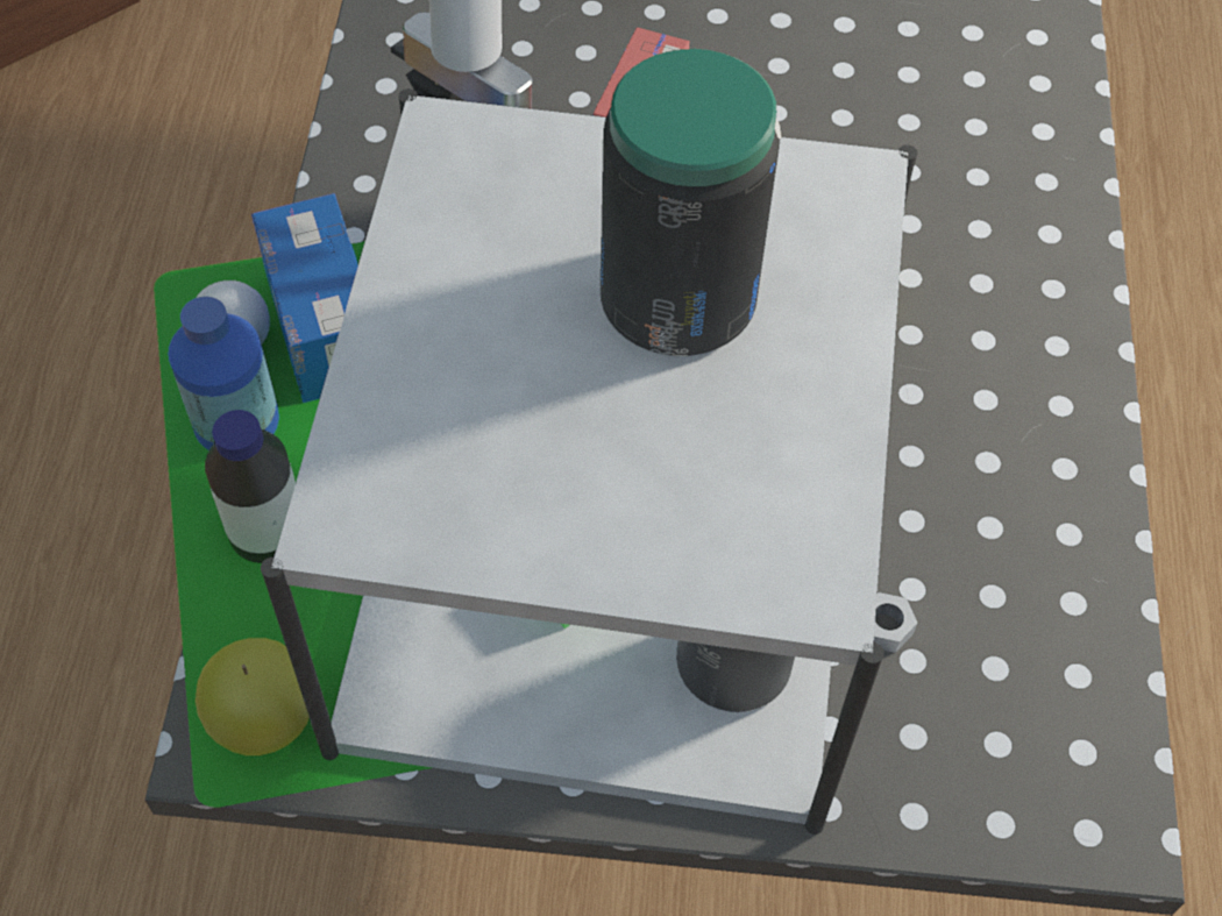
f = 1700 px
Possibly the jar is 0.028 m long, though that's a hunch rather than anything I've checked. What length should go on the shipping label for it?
Along its longest axis, the jar measures 0.167 m.
